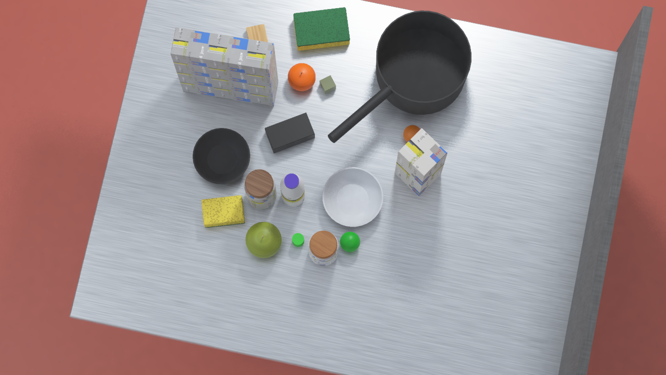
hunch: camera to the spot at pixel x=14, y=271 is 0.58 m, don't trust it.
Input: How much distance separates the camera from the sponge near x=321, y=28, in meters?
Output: 3.6 m
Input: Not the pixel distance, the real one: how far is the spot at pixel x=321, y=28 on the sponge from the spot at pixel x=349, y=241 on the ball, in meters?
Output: 0.47 m
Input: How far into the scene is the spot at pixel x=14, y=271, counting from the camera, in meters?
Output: 4.21 m
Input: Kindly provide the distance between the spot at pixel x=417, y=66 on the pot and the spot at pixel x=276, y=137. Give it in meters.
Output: 0.35 m
